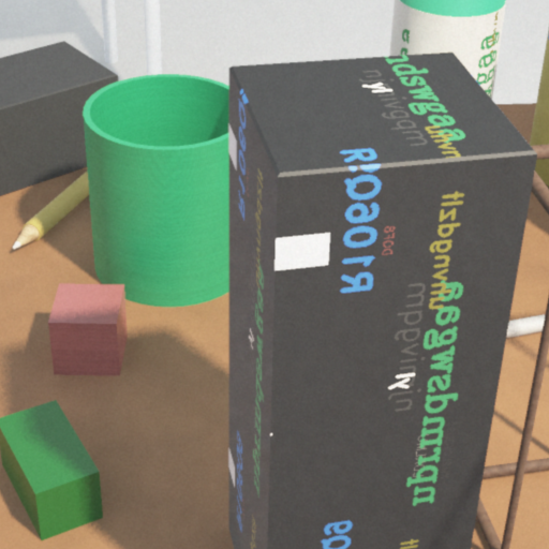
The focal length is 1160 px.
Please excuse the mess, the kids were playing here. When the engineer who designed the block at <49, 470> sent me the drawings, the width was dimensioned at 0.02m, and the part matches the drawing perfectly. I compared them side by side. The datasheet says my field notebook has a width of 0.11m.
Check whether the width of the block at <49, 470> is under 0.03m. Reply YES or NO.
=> YES
